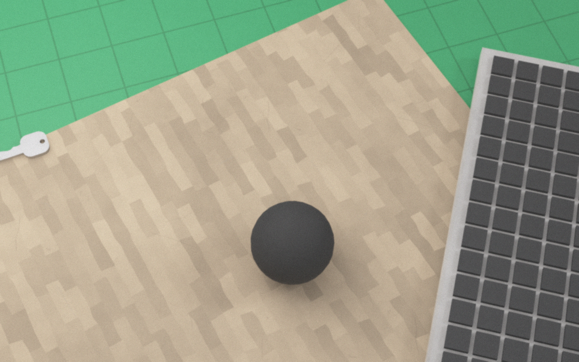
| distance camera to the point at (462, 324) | 0.652 m |
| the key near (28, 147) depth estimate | 0.727 m |
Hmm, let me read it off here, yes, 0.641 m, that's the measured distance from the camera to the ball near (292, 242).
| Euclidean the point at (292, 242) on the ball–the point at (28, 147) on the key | 0.226 m |
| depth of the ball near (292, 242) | 0.641 m |
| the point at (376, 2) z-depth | 0.812 m |
